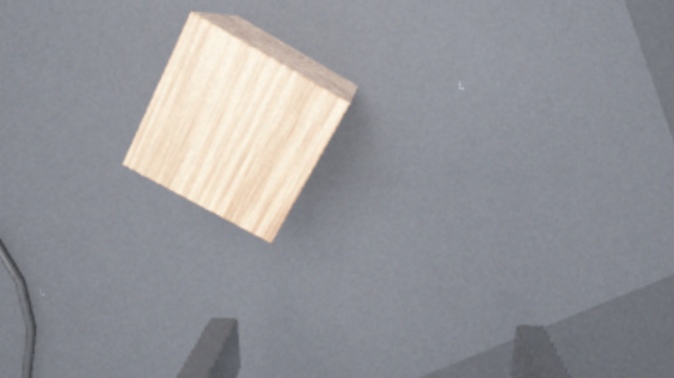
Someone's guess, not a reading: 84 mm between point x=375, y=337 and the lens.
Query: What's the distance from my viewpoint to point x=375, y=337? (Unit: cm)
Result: 20.6 cm
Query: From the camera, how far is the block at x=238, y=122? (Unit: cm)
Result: 14 cm
